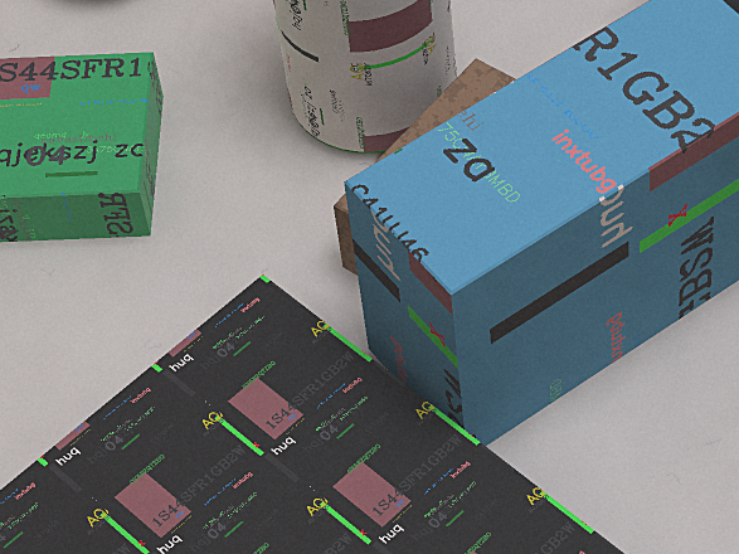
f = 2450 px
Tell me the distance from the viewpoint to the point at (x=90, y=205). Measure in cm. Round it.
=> 92
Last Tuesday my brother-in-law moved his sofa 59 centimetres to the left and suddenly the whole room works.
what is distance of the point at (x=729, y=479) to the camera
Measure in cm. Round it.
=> 84
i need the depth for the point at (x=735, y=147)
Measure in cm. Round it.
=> 83
